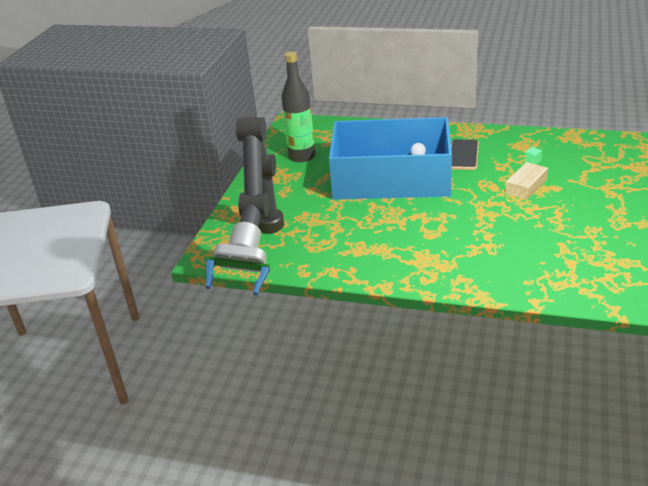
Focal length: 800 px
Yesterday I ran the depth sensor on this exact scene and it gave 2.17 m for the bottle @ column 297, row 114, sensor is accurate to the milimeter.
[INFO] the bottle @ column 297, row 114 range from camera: 2.17 m
